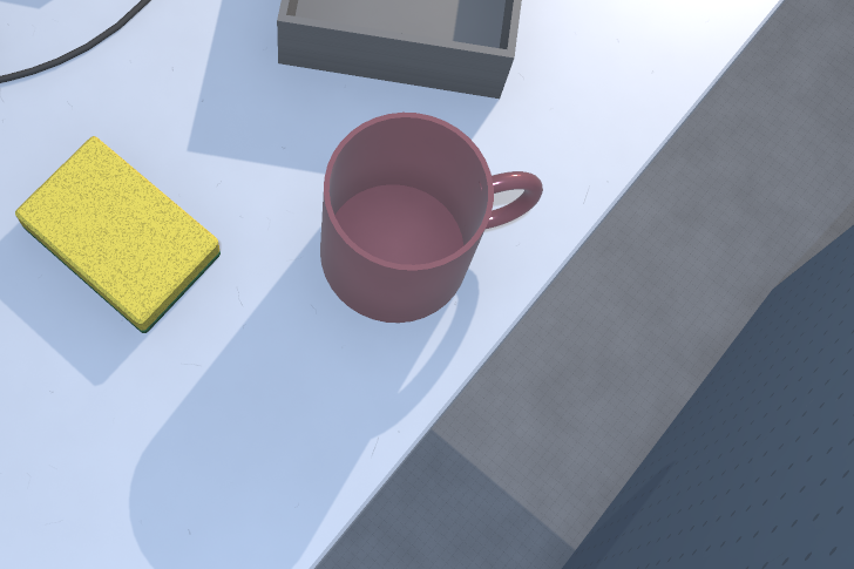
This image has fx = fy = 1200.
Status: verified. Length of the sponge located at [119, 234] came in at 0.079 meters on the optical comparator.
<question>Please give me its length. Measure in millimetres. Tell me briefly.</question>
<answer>79 mm, as you mentioned.</answer>
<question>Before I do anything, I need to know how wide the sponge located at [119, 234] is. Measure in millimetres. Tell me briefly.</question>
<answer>51 mm</answer>
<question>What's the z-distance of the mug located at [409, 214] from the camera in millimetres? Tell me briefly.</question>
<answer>That's 535 mm.</answer>
